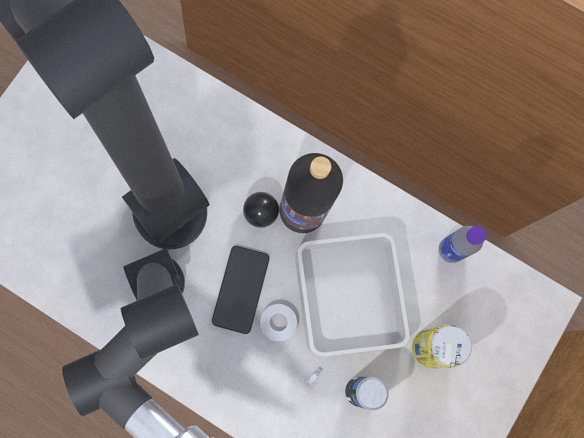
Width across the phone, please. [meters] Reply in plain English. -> 0.07 metres or so.
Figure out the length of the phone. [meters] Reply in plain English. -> About 0.15 metres.
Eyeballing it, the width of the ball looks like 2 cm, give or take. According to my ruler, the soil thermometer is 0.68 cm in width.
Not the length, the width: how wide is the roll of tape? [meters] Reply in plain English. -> Somewhere near 0.07 metres.
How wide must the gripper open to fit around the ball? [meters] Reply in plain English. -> I'd say 0.06 metres.
